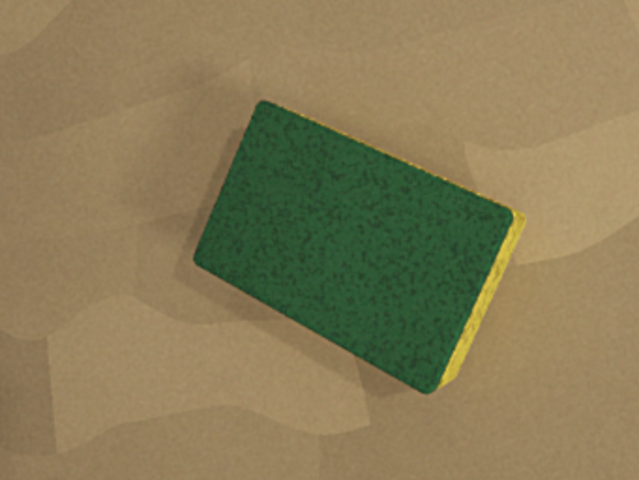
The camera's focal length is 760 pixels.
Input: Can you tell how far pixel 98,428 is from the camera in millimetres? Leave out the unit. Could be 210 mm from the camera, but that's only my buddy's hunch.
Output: 321
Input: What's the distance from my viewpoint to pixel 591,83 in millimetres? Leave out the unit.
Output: 241
